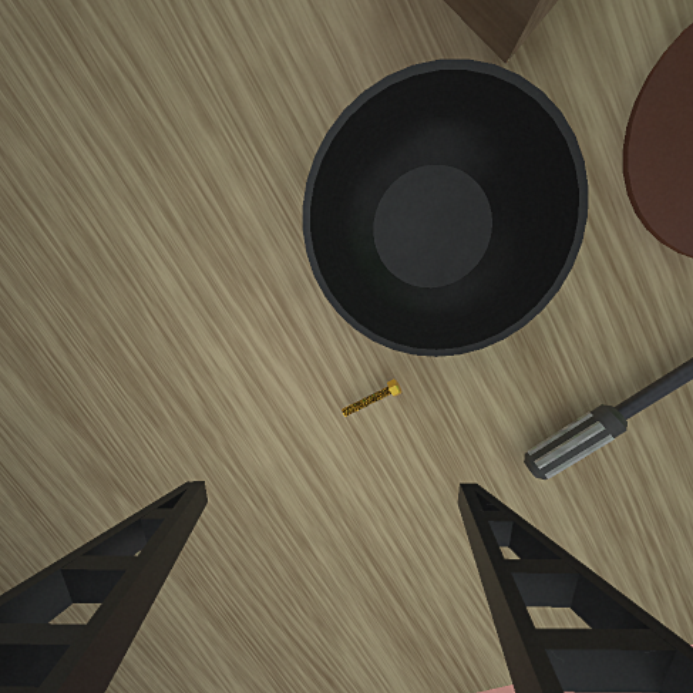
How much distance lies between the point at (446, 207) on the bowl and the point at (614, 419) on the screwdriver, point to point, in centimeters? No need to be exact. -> 13 centimeters
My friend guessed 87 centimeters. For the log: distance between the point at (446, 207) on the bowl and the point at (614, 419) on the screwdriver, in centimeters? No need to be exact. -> 13 centimeters
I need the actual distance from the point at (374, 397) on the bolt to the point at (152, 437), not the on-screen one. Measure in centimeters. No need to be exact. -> 14 centimeters
